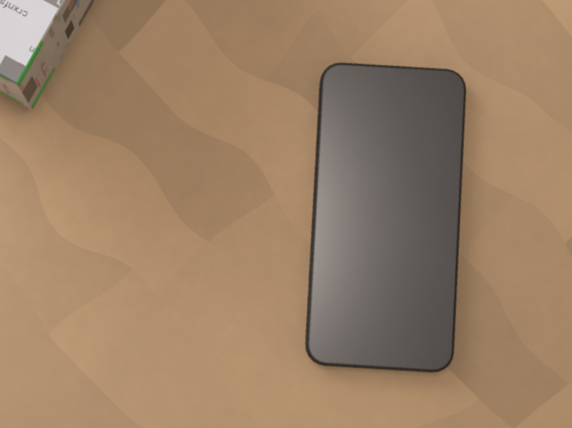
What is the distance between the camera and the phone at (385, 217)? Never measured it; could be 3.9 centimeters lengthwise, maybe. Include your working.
Physical span ≈ 16.0 cm
Edges: (378, 368), (395, 66)
Apparent span = √((395 - 378)² + (368 - 66)²) = 302 px
Focal length ≈ 2070 px
Distance from the camera = focal length · physical span / apparent span = 2070 · 16.0 / 302 = 109.7 cm
